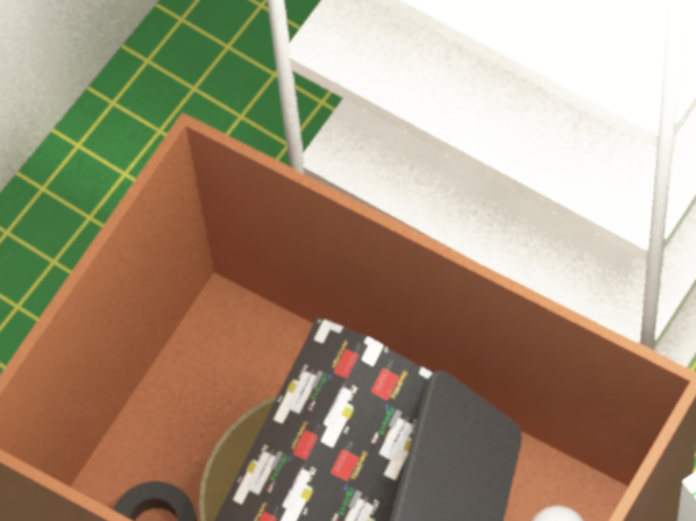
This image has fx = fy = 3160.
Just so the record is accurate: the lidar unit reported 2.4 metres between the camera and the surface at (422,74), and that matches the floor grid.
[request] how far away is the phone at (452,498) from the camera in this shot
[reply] 2.41 metres
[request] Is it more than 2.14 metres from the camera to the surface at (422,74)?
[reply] Yes
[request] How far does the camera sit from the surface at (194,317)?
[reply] 2.73 metres
